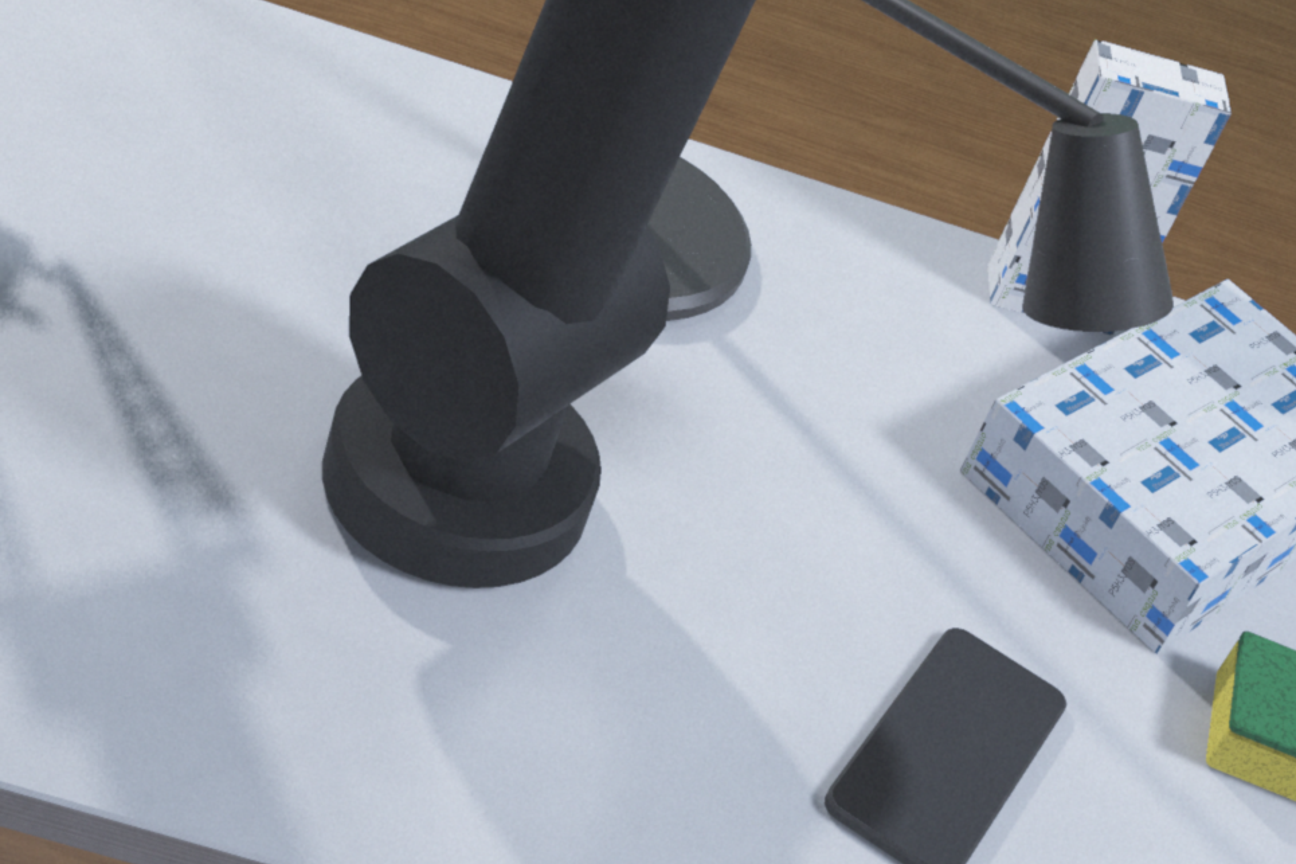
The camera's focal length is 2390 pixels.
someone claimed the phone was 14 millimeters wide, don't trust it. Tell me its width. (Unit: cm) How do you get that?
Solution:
Distance ≈ 116.0 cm
Opposite edges: (885, 713), (1009, 795)
Apparent span = √((1009 - 885)² + (795 - 713)²) = 149 px
Actual span = distance × apparent span / focal length = 116.0 × 149 / 2390 = 7.2 cm
